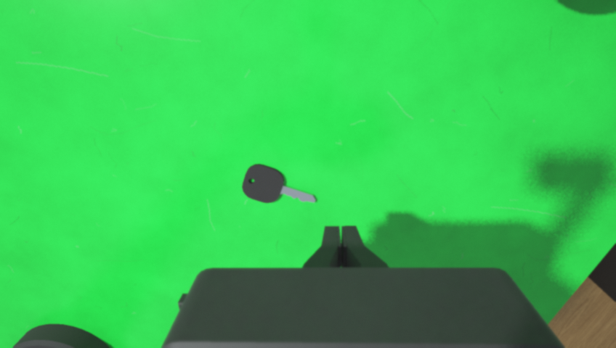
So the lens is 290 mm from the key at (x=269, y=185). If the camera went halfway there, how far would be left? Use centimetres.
14.5cm
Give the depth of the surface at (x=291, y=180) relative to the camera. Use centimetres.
about 29.2cm
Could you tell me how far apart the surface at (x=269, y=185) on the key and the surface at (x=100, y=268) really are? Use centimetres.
about 19.7cm
